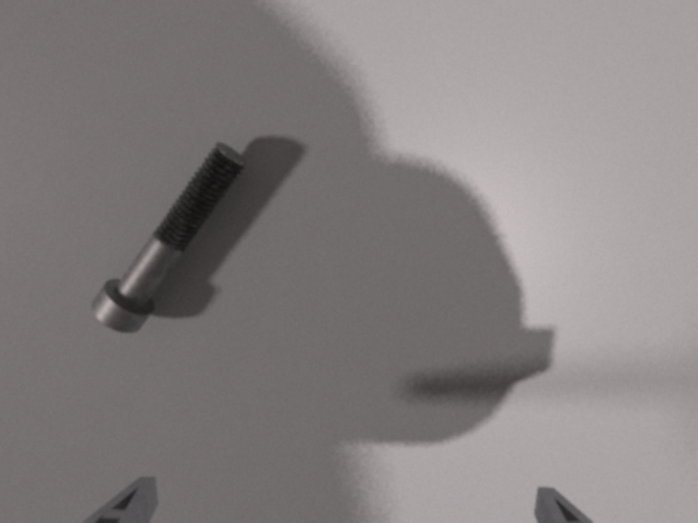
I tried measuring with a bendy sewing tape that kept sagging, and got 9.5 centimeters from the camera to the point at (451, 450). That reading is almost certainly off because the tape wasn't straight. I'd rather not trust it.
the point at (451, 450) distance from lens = 14.4 centimeters
